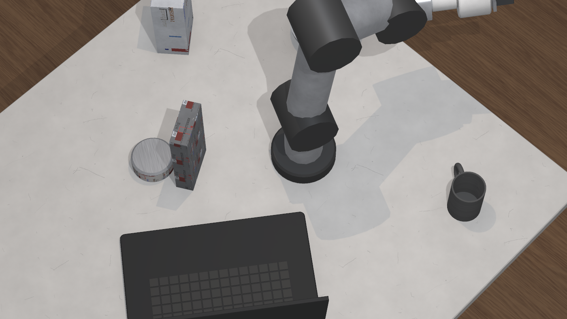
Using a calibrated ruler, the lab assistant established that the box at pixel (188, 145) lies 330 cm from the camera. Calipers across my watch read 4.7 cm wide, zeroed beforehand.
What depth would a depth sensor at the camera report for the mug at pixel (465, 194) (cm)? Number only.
349
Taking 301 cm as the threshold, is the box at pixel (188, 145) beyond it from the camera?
yep
